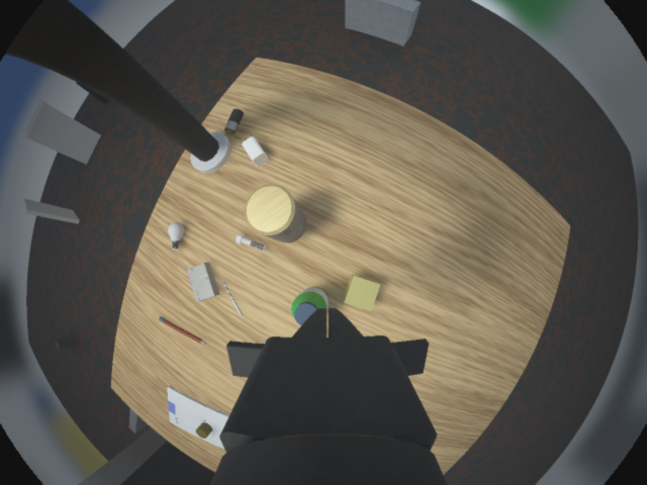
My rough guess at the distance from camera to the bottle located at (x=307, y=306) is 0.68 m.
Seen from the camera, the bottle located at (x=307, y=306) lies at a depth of 0.276 m.
